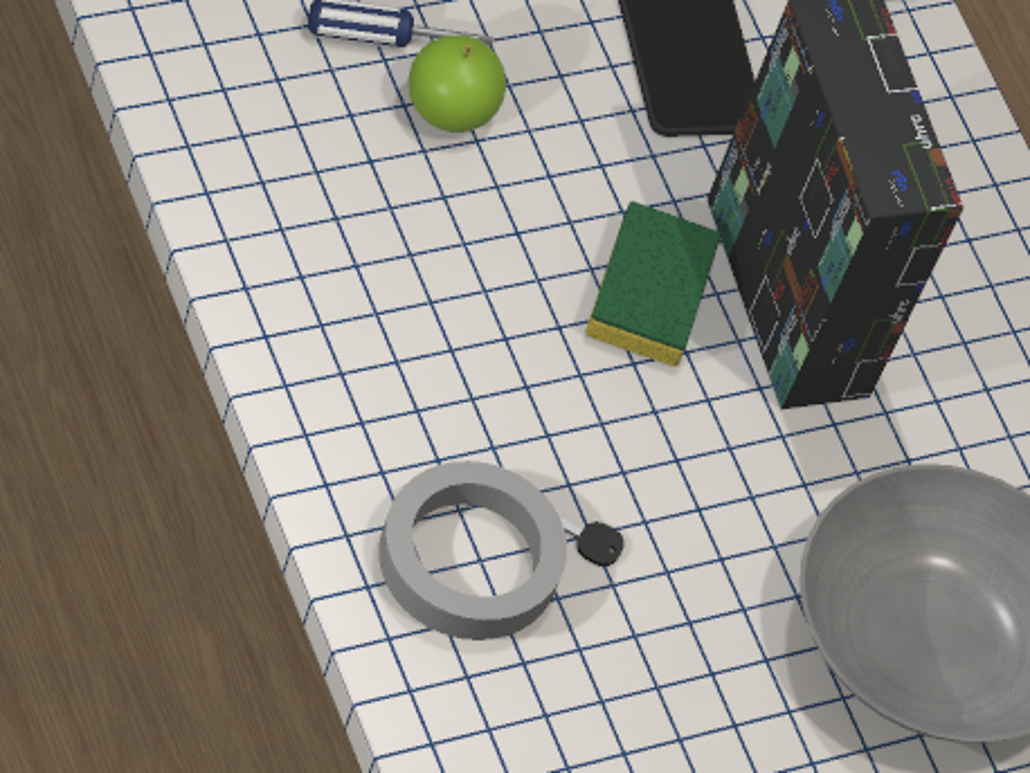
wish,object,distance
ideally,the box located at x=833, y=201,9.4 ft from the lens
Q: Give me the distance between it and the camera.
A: about 8.4 ft
